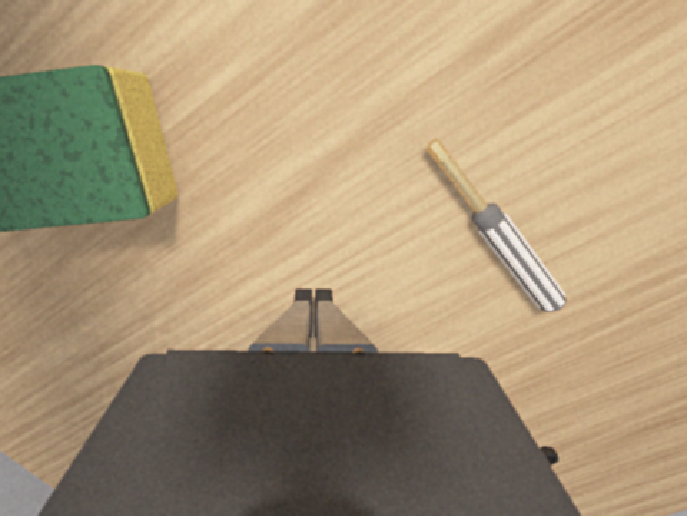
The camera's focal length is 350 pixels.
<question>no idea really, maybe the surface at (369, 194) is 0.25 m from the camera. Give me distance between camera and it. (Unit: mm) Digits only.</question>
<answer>191</answer>
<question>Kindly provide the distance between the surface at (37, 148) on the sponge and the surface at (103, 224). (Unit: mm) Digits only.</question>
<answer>61</answer>
